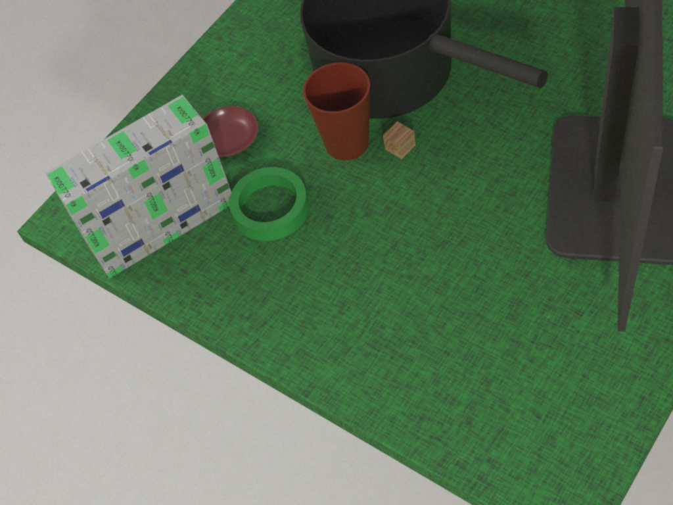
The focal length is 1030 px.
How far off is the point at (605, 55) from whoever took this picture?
55.9 inches.
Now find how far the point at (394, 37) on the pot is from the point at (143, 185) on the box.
18.1 inches.
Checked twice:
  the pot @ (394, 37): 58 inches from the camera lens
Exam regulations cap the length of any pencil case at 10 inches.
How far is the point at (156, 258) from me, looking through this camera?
52 inches.
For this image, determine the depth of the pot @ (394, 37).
58 inches.
